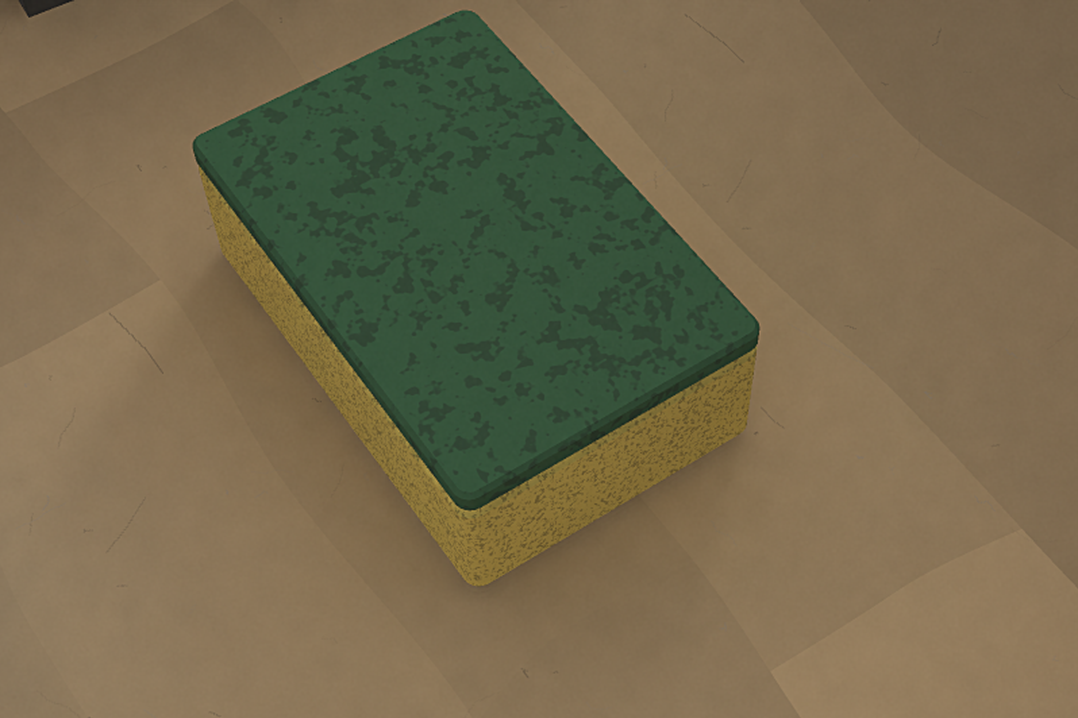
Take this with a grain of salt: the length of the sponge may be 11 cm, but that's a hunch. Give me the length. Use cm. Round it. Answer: 12 cm
